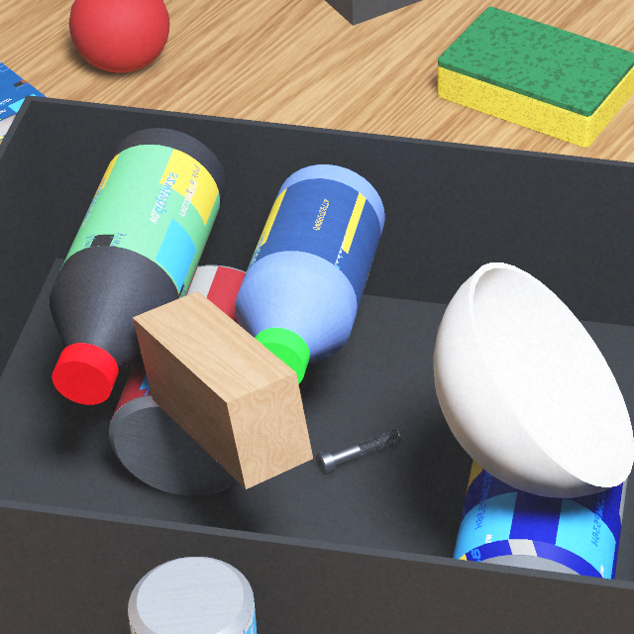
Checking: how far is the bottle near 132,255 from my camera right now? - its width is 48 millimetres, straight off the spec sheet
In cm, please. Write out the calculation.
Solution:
Actual span = 4.8 cm (given)
Endpoints: (73, 241), (186, 293)
Span in the image = √((186 − 73)² + (293 − 241)²) = 124 px
Focal length ≈ 2000 px
Distance from the camera = focal length × actual span / span in the image = 2000 × 4.8 / 124 = 77.4 cm
